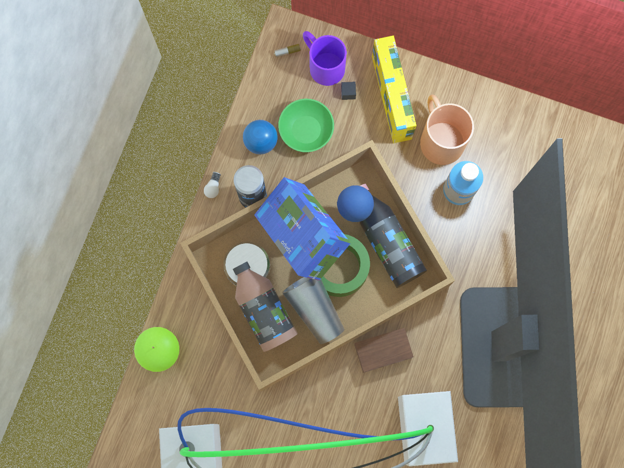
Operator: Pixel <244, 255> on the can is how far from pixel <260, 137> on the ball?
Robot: 22 centimetres
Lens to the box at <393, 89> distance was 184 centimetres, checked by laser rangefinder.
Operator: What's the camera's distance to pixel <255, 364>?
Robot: 183 centimetres
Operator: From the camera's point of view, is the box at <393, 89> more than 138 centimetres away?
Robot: Yes
